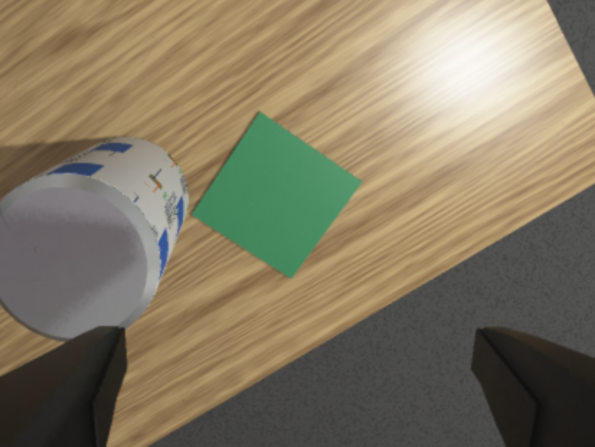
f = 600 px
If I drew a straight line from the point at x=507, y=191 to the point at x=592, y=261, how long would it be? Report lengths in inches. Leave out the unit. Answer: 2.7
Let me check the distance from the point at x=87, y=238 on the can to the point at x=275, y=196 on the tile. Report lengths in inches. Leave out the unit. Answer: 5.5
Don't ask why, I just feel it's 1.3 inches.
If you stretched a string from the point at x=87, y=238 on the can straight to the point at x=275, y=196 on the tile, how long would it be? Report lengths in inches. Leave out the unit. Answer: 5.5
